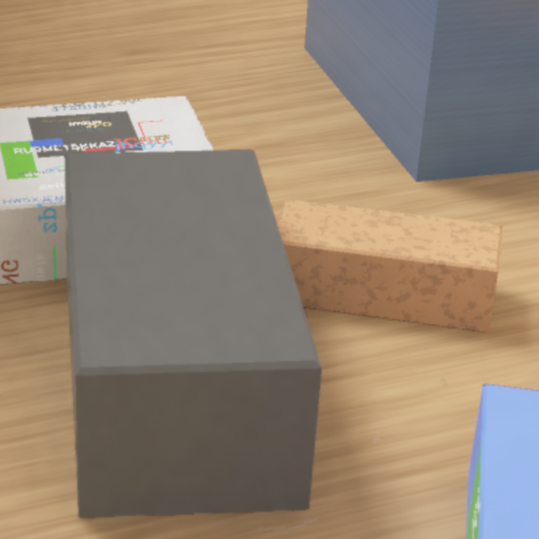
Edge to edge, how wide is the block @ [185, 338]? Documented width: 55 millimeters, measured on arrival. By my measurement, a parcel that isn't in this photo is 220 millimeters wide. 55 millimeters.
